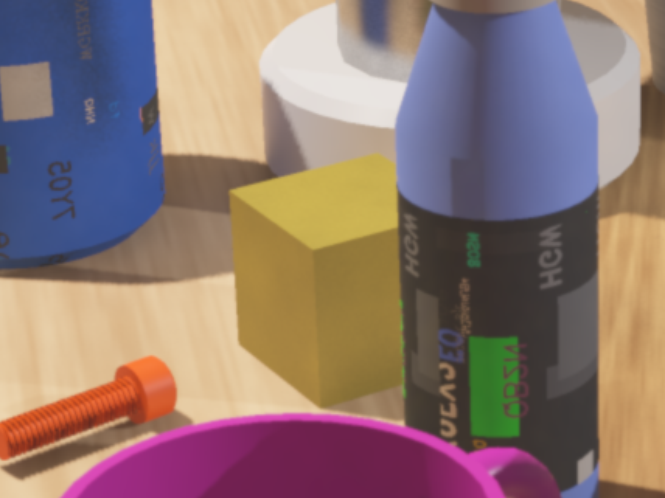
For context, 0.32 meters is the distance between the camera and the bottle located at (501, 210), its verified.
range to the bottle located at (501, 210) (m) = 0.32
